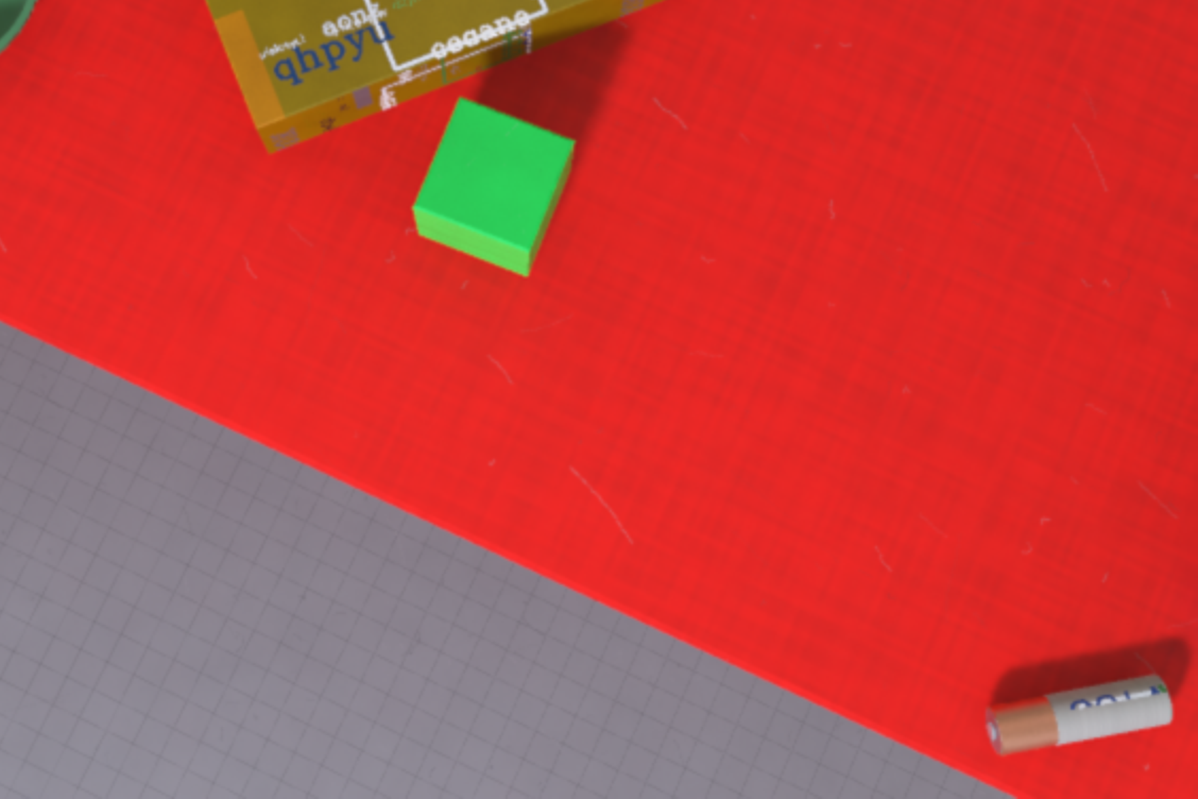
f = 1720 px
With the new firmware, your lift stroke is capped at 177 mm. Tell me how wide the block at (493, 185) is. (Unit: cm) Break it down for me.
Depth ≈ 64.1 cm
Endpoints: (433, 162), (554, 210)
Size in pixels = √((554 − 433)² + (210 − 162)²) = 130 px
Real size = depth × size in pixels / focal length = 64.1 × 130 / 1720 = 4.8 cm
